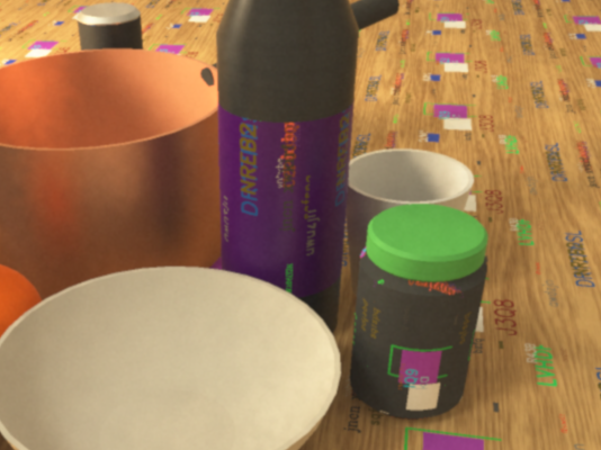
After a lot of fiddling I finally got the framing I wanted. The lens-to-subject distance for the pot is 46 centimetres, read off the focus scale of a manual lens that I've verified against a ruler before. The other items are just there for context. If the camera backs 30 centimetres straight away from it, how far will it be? 76 centimetres
